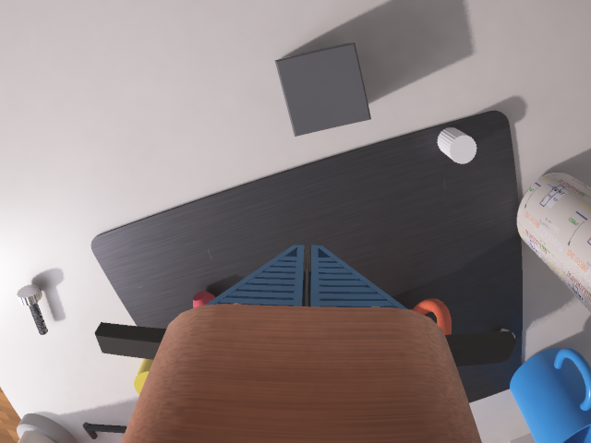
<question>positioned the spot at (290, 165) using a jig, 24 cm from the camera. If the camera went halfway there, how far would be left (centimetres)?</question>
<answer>That comes to 12cm.</answer>
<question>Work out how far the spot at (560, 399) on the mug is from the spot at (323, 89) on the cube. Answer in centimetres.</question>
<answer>Straight line: 29.9cm.</answer>
